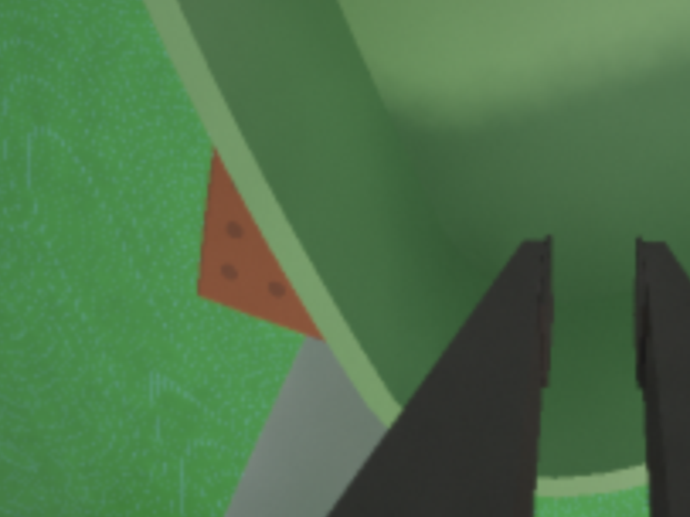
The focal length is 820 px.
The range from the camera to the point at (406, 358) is 17.6 cm.
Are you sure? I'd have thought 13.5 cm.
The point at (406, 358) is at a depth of 17.6 cm.
